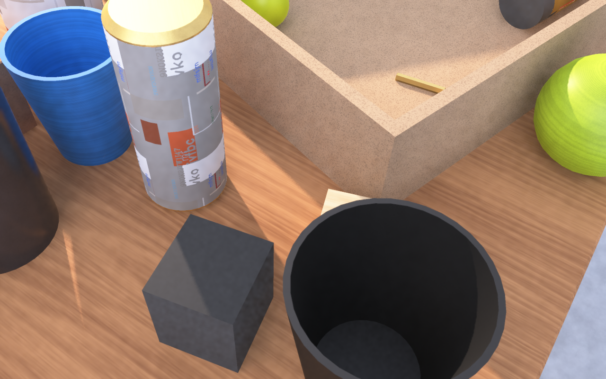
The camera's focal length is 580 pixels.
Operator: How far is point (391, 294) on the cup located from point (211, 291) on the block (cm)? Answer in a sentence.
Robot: A string stretched from point (391, 294) on the cup to point (211, 291) on the block would measure 9.5 centimetres.
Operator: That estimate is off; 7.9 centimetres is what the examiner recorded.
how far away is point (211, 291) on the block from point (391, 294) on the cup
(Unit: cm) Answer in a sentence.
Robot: The vector from point (391, 294) on the cup to point (211, 291) on the block has a length of 7.9 centimetres.
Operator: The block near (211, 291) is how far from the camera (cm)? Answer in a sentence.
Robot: The block near (211, 291) is at a depth of 22.6 centimetres.
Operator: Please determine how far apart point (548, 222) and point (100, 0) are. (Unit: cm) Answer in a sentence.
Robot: Between point (548, 222) and point (100, 0), the distance is 31 centimetres.
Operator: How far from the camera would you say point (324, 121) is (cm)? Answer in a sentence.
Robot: The distance between the lens and point (324, 121) is 30.2 centimetres.
